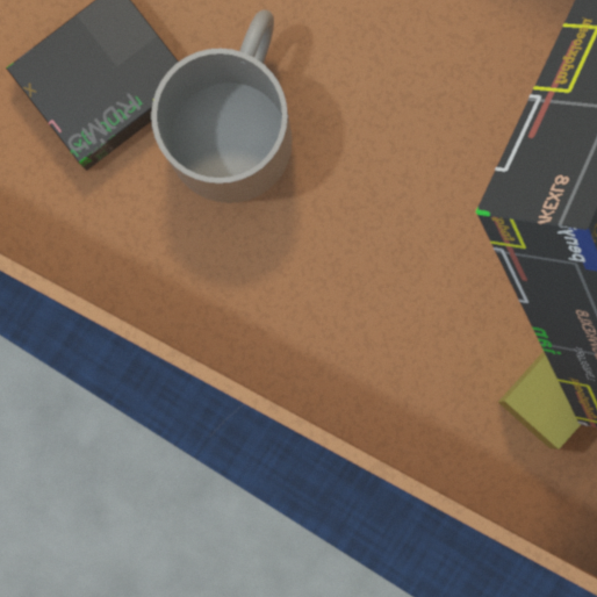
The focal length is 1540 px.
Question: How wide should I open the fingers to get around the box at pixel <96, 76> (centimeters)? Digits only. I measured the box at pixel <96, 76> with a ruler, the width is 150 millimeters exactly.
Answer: 15

